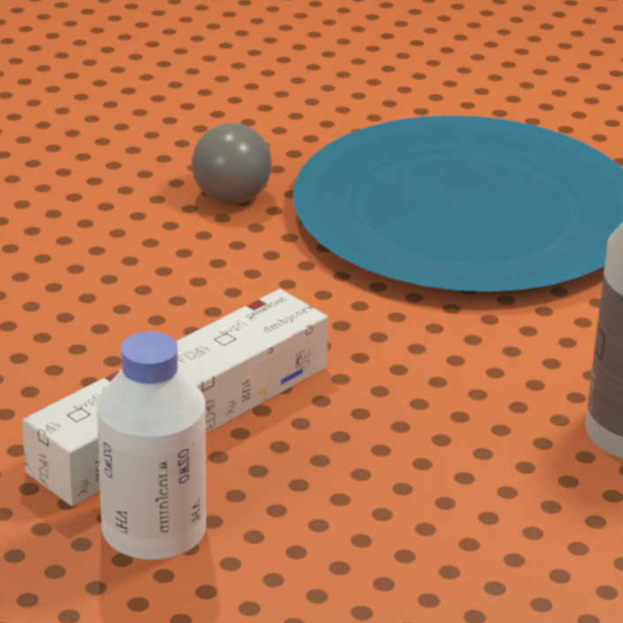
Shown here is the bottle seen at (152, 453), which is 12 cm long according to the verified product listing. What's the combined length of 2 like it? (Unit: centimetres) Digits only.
24
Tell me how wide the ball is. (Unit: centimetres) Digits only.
5.2
